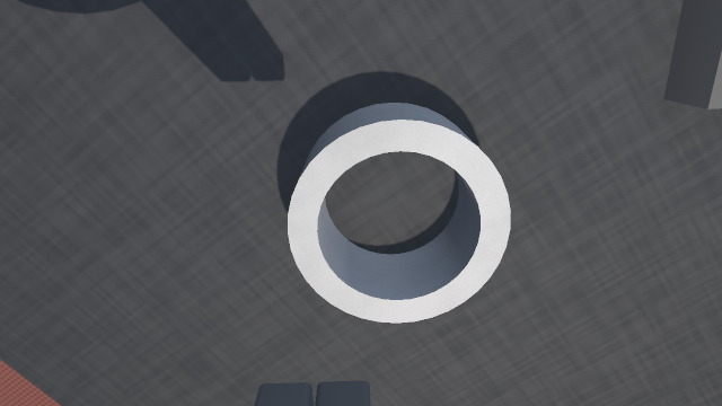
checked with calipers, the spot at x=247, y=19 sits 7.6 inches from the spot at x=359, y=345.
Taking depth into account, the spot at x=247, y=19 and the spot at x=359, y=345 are 7.6 inches apart.
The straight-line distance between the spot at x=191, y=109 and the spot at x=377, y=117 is 3.9 inches.
